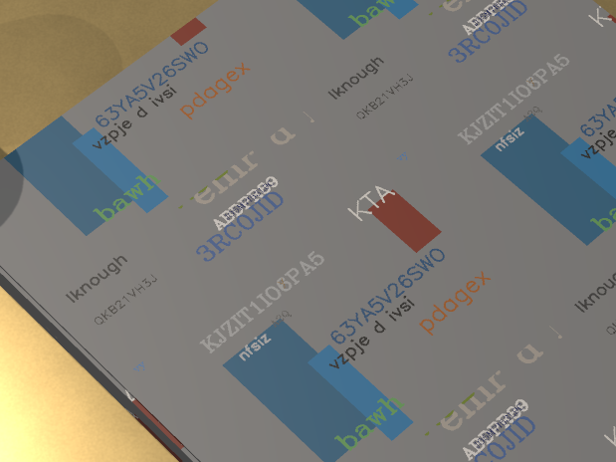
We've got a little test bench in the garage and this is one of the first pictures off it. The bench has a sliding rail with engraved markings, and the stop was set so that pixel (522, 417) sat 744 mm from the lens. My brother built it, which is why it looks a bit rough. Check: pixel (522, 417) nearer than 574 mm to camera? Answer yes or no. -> No.
